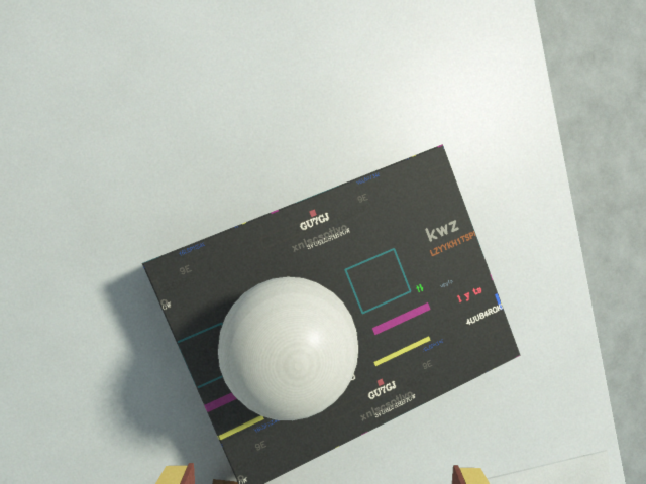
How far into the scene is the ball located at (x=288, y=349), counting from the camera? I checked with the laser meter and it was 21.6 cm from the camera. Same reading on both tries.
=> It's 21.6 cm away.
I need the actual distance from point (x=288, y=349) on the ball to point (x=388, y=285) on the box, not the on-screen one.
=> Straight line: 10.5 cm.
